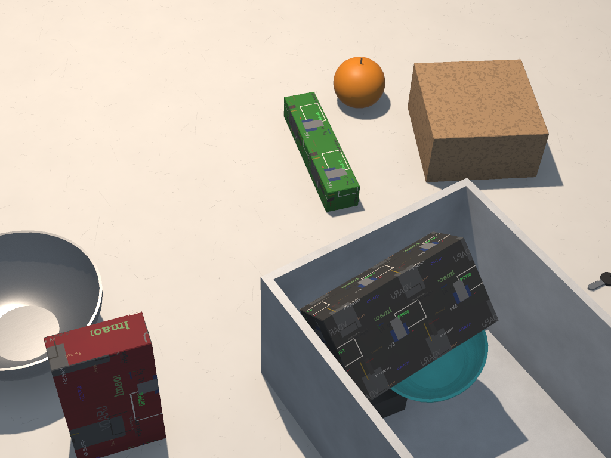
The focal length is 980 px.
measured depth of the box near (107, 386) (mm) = 915
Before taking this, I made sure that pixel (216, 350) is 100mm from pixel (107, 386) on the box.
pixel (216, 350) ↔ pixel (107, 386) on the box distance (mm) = 100
